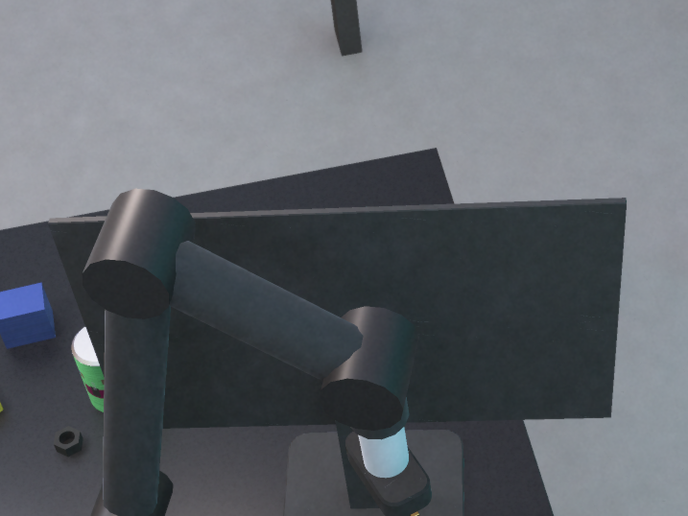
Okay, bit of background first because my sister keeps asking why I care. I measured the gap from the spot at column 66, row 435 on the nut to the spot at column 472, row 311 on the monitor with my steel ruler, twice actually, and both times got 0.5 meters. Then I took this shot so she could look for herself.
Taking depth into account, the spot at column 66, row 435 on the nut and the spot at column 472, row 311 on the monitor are 0.5 meters apart.
